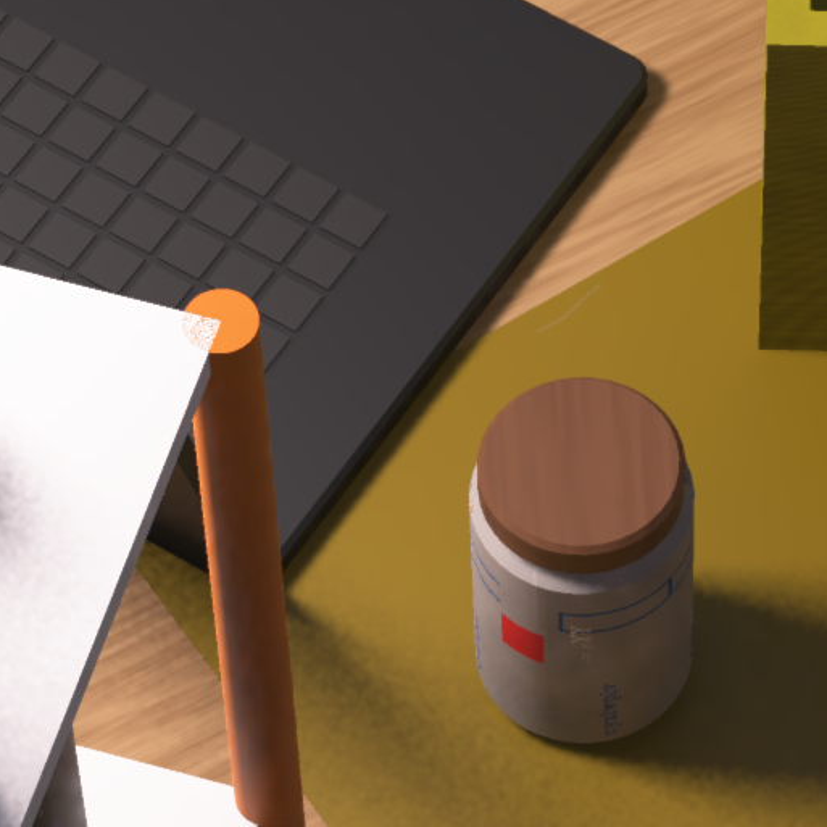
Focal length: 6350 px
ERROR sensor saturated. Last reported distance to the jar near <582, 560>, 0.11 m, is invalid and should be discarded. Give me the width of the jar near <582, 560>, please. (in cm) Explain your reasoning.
Distance from the camera: about 191.6 cm
Edges: (473, 560), (692, 560)
Apparent span = 692 - 473 = 219 px
True span = distance from the camera * apparent span / focal length = 191.6 * 219 / 6350 = 6.6 cm
